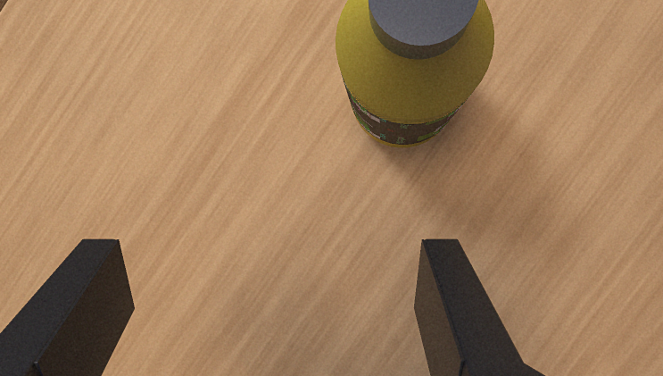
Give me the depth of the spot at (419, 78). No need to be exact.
roughly 0.16 meters
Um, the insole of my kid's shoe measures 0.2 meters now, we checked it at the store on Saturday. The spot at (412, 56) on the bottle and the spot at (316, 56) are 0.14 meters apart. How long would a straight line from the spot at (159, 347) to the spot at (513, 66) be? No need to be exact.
roughly 0.26 meters
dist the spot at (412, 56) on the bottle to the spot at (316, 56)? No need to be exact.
0.14 meters
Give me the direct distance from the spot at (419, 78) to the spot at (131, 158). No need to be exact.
roughly 0.2 meters
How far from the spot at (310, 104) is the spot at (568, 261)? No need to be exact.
roughly 0.17 meters
